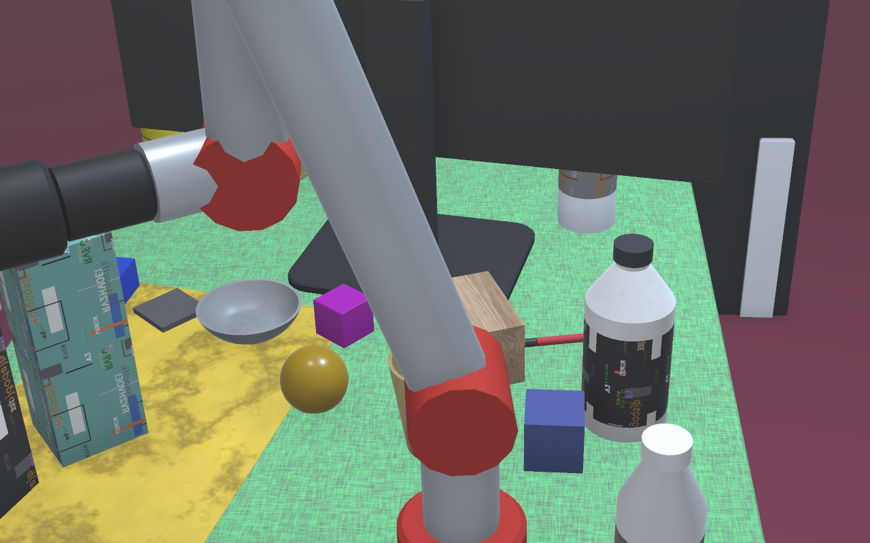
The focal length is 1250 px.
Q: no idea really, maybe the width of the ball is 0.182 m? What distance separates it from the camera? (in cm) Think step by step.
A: True size ≈ 5.5 cm
Edges: (290, 355), (338, 403)
Size in pixels = √((338 - 290)² + (403 - 355)²) = 68 px
Depth = focal length × true size / size in pixels = 1250 × 5.5 / 68 = 101.1 cm
